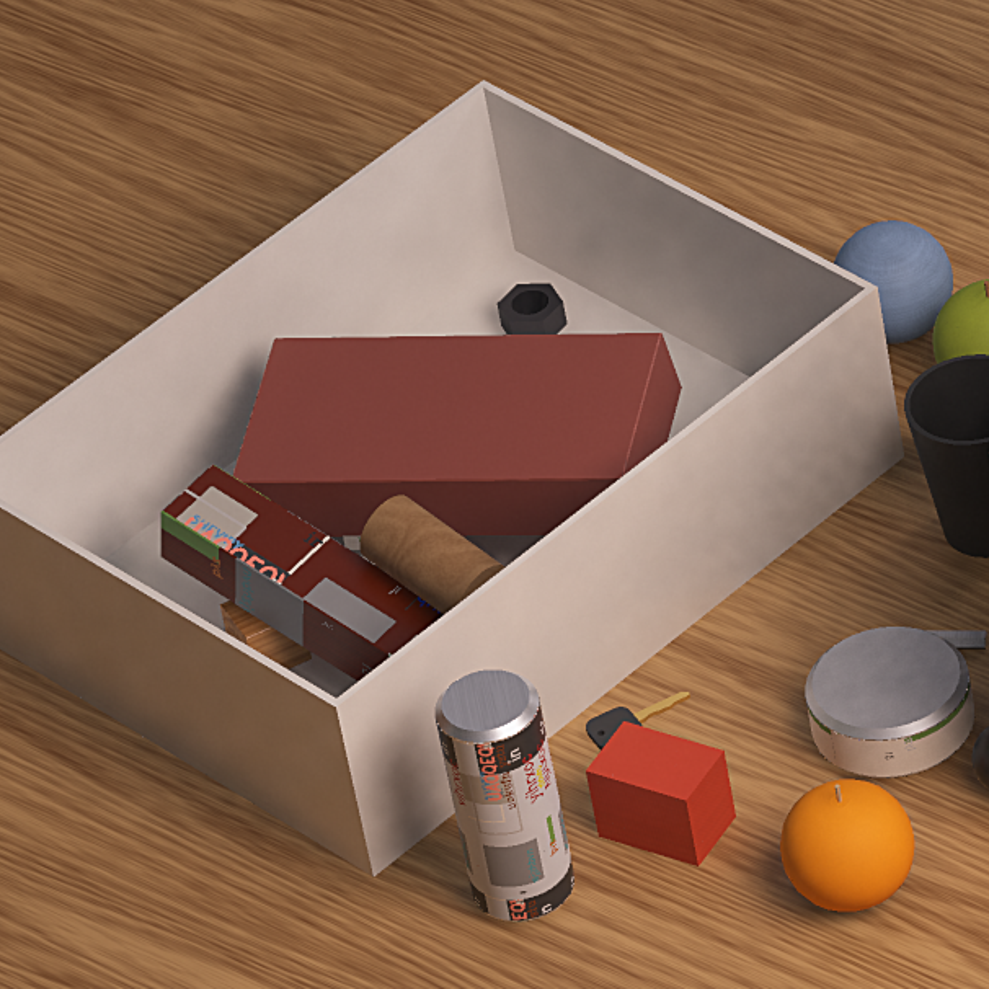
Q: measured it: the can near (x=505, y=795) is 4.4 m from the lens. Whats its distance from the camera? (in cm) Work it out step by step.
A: Distance from the camera = 440.0 cm, as given
So the depth is 440.0 cm.
